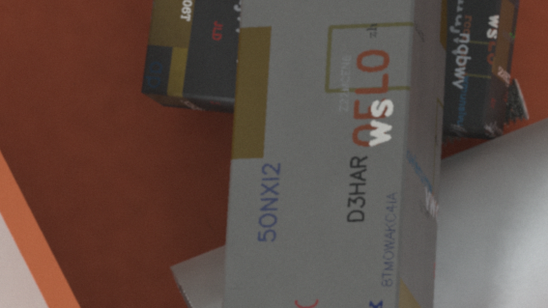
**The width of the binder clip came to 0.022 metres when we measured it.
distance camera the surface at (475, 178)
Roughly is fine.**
about 1.5 metres

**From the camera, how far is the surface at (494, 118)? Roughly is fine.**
about 1.5 metres

